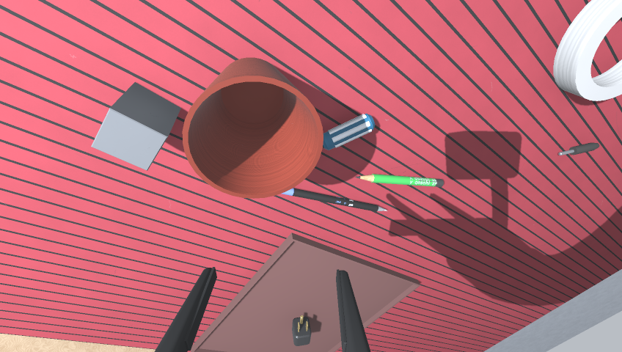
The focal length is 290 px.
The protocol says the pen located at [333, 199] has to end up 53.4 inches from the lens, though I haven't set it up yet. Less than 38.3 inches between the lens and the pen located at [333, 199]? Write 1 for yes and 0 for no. 1
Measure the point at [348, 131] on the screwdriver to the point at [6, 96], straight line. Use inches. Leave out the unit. 10.4
